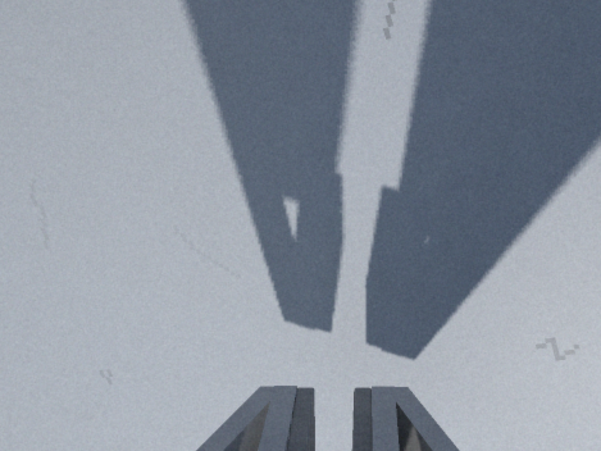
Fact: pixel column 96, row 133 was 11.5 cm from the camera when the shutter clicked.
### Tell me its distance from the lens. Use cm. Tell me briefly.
11.5 cm from the camera.

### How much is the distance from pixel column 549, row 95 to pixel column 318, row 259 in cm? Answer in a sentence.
I get 3.5 cm.

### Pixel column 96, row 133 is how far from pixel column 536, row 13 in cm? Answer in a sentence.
It comes to 5.7 cm.

